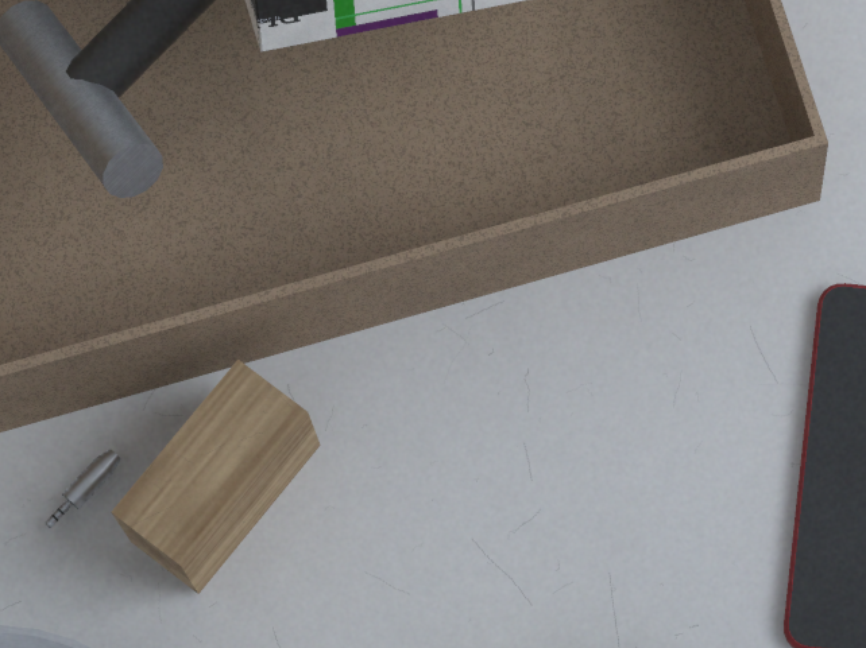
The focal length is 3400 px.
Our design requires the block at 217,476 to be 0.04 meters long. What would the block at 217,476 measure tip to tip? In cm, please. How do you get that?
Depth: about 138.3 cm
Endpoints: (151, 557), (284, 395)
Apparent size = sqrt((284 - 151)^2 + (557 - 395)^2) = 210 px
True size = depth * apparent size / focal length = 138.3 * 210 / 3400 = 8.5 cm
